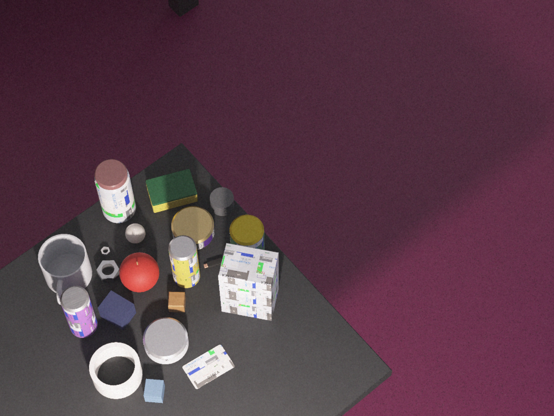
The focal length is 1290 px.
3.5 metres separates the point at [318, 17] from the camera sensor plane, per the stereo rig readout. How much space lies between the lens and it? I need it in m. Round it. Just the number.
3.5
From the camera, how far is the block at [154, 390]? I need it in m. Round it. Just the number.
2.1
